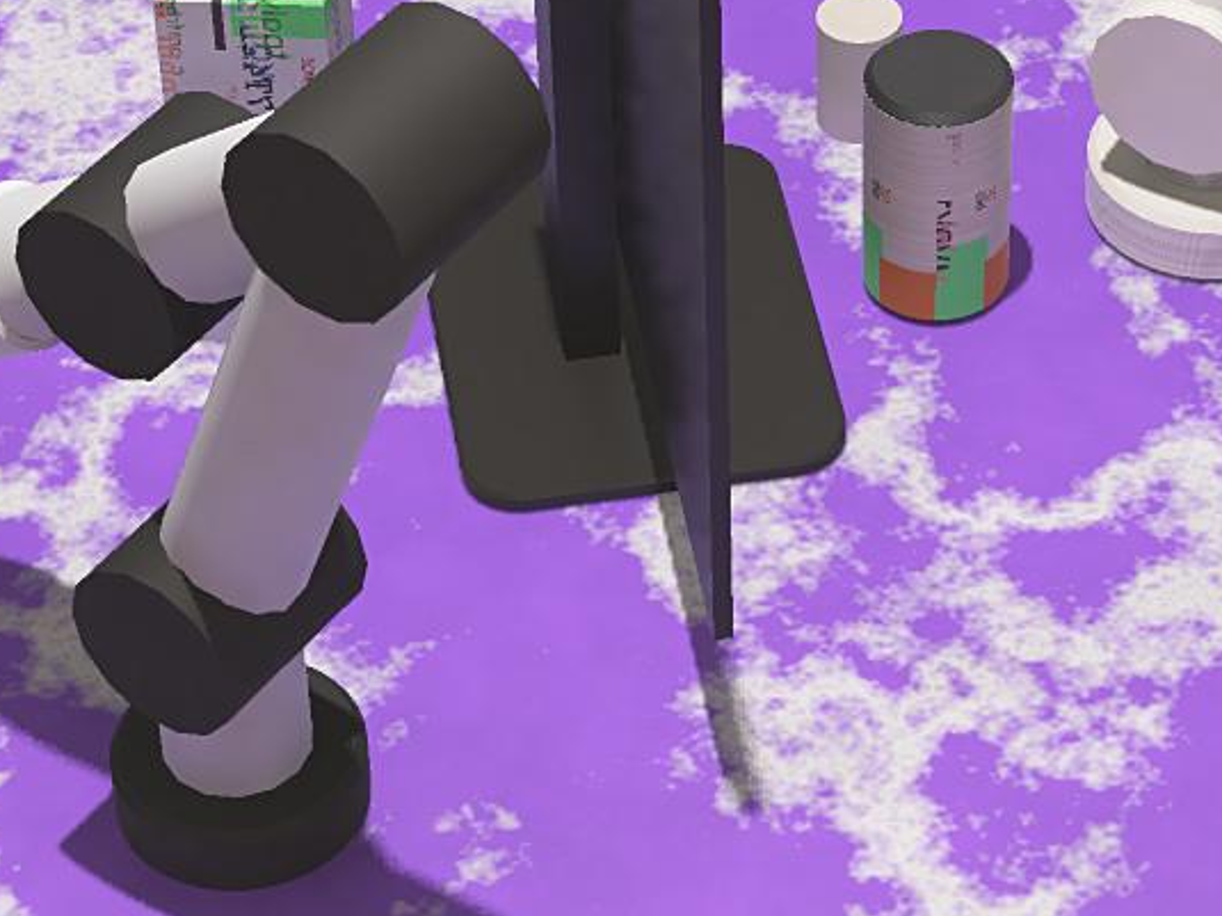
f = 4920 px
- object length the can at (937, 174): 0.4 feet
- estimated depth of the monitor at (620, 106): 6.8 feet
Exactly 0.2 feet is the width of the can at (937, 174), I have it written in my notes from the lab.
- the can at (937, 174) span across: 0.2 feet
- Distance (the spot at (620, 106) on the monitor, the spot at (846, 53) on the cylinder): 0.7 feet
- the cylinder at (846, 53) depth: 7.1 feet
